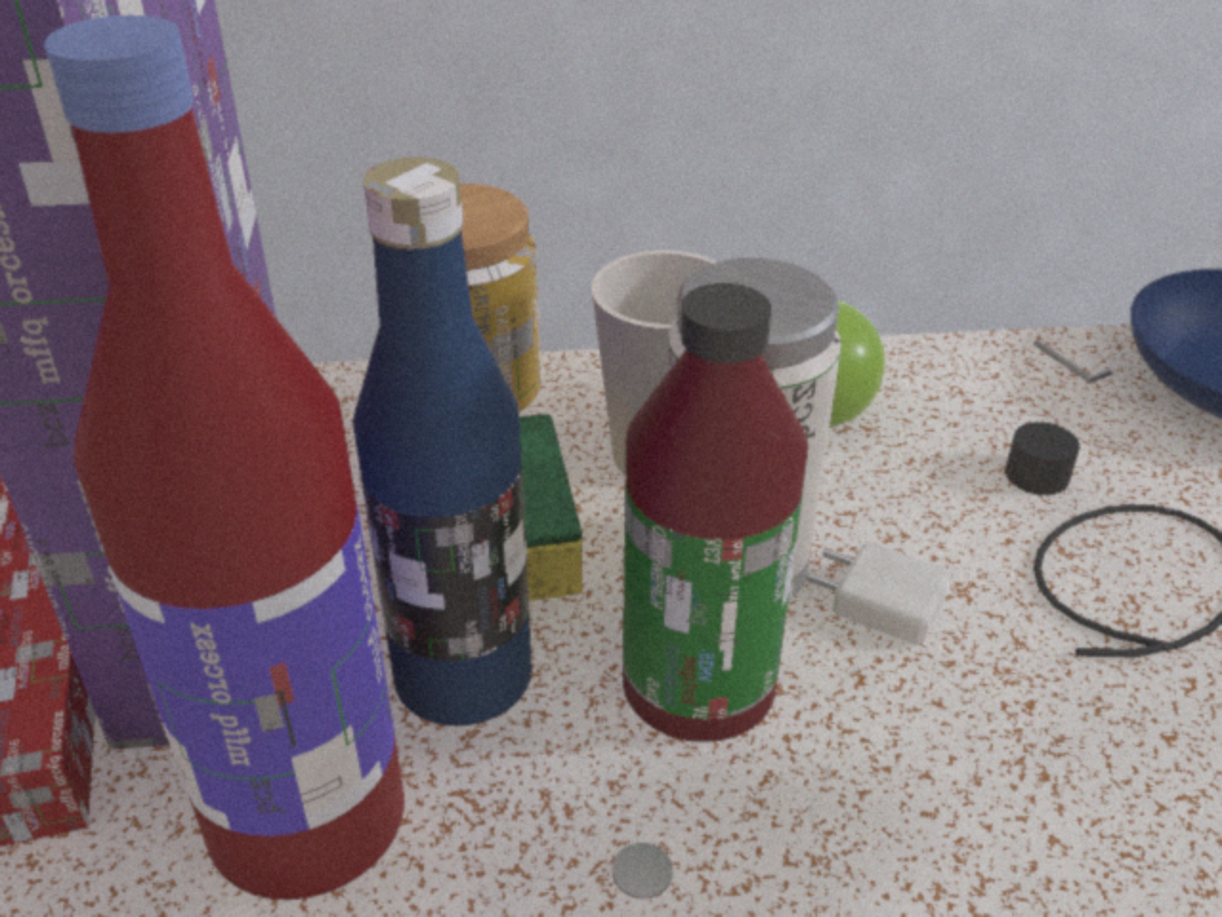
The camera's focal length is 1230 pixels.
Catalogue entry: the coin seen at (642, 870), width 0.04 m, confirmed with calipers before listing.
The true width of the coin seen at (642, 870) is 0.04 m.
